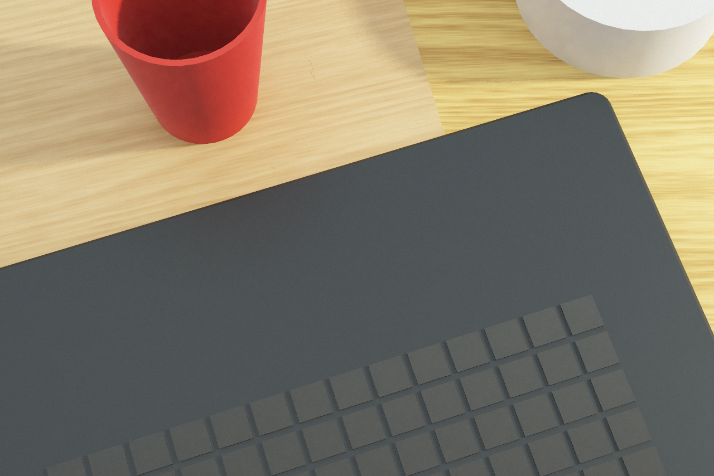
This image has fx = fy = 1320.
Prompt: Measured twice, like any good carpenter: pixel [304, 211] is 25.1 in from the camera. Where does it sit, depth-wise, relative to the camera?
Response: 25.1 in

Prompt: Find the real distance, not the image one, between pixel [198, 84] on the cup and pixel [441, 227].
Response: 5.4 in

